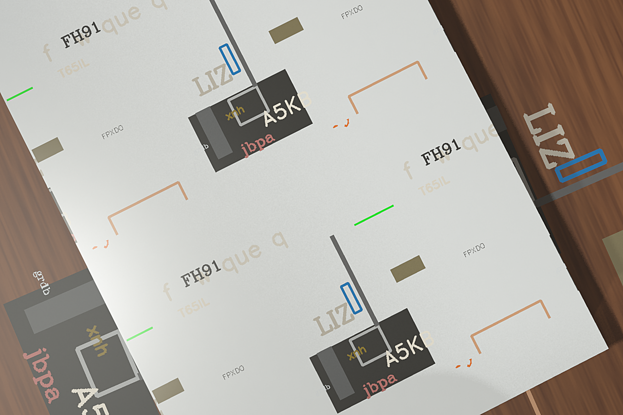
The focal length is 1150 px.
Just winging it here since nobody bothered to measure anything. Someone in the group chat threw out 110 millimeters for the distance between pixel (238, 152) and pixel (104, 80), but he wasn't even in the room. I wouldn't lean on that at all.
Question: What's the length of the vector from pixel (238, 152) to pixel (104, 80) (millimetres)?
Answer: 58 millimeters

